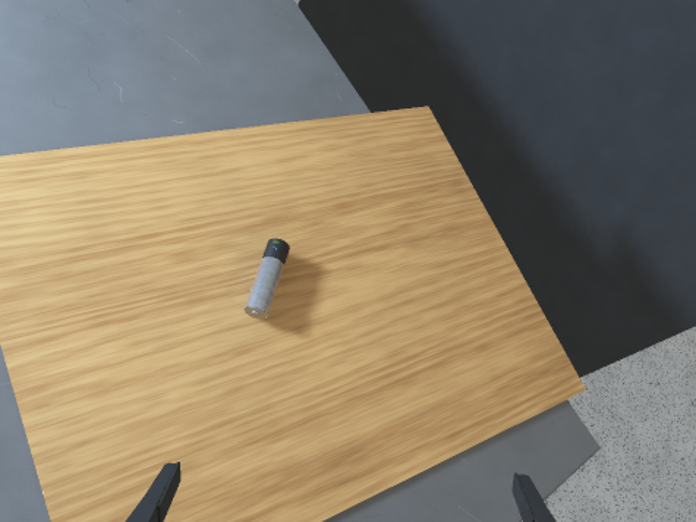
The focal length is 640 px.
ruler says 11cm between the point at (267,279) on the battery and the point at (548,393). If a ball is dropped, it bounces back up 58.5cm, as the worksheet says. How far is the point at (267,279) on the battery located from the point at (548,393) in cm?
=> 11
